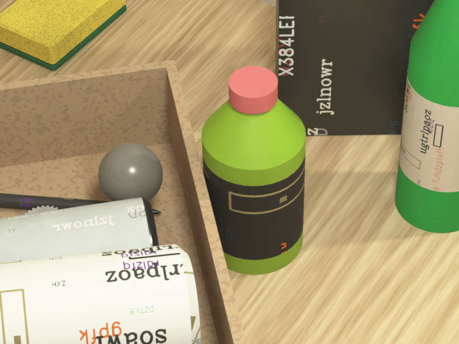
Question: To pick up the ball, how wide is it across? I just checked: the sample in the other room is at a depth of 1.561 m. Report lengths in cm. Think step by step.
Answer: Depth: about 83.6 cm
Opposite edges: (98, 172), (162, 172)
Span in pixels = 162 - 98 = 64 px
Focal length: about 1280 px
True span = depth * span in pixels / focal length = 83.6 * 64 / 1280 = 4.2 cm
